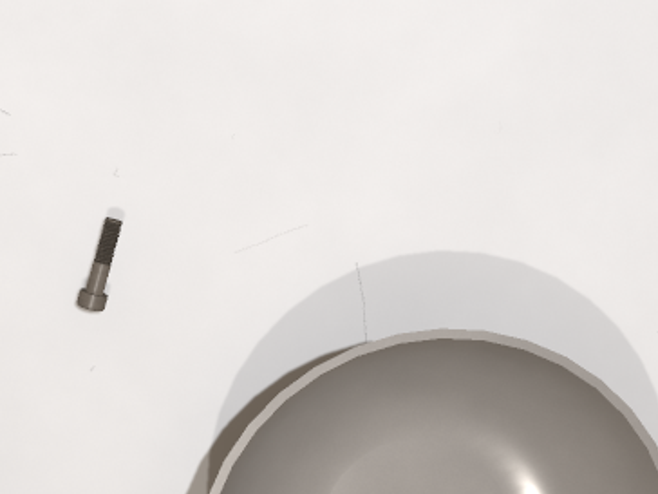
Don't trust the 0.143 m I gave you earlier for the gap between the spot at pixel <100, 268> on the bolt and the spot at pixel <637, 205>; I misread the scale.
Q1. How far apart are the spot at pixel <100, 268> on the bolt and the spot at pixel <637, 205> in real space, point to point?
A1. Looks like 0.178 m.

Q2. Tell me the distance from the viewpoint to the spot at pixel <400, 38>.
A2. Looks like 0.432 m.

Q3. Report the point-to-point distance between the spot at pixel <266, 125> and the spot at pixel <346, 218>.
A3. Just about 0.04 m.

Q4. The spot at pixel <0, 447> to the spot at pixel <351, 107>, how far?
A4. 0.16 m

